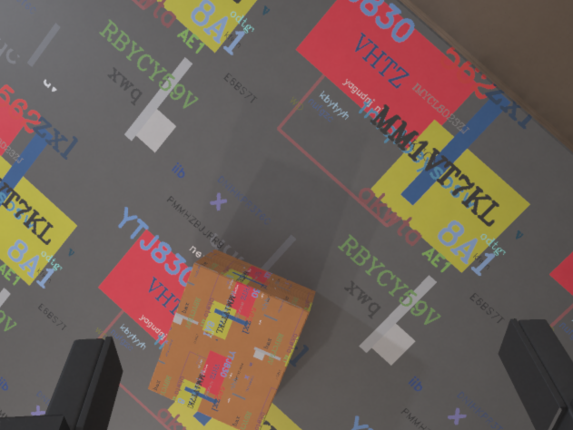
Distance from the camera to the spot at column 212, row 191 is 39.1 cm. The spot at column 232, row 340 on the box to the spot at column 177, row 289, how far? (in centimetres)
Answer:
8.2 cm.
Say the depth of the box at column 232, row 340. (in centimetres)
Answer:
34.7 cm.
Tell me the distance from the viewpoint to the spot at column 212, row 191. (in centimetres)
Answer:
39.1 cm.
